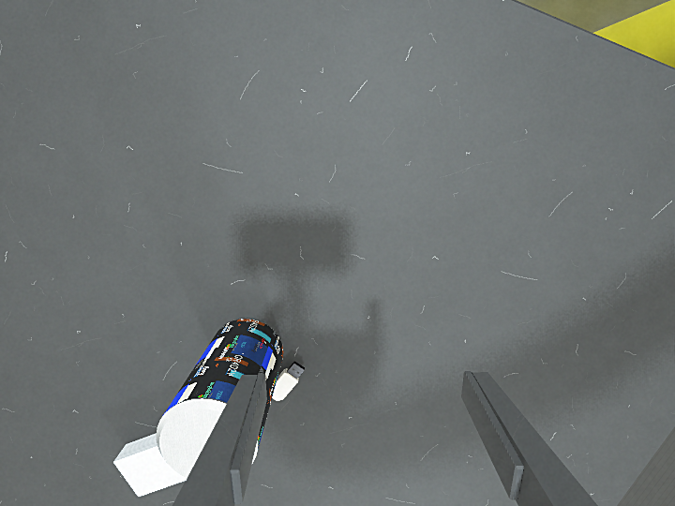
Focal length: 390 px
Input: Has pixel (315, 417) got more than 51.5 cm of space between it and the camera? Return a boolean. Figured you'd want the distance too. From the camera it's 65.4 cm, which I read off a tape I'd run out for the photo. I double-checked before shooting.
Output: true
